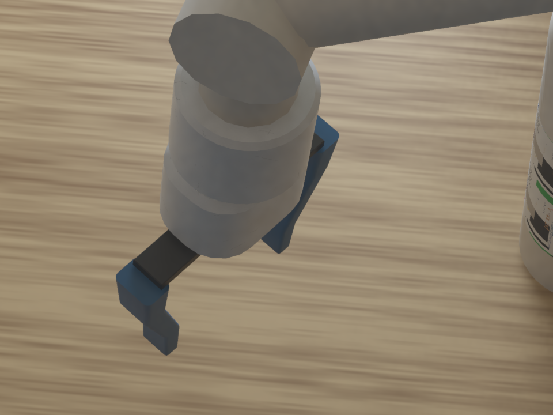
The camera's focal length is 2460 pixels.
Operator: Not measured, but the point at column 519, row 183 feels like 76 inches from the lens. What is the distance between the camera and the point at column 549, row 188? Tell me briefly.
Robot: The camera is separated from the point at column 549, row 188 by 60 inches.
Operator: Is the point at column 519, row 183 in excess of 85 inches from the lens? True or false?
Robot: False
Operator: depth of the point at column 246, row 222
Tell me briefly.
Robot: The depth of the point at column 246, row 222 is 48 inches.
